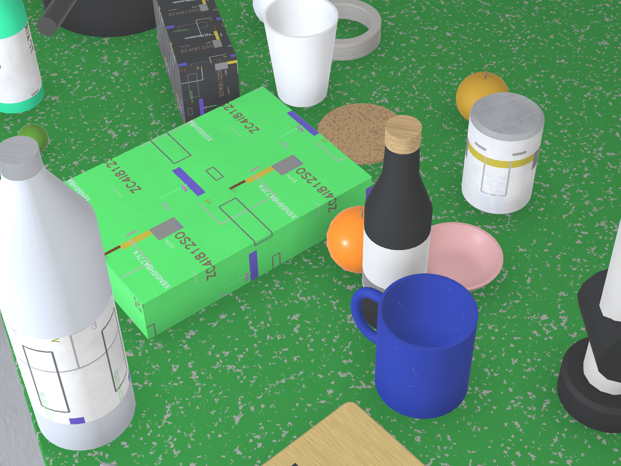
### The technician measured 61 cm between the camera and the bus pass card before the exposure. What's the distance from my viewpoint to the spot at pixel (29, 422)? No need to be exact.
Close to 184 cm.

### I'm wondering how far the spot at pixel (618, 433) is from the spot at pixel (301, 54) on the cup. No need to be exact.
I get 53 cm.

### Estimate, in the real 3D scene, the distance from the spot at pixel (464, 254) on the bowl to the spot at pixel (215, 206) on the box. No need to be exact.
It comes to 25 cm.

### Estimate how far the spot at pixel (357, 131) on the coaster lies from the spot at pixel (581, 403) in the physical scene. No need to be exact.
Roughly 43 cm.

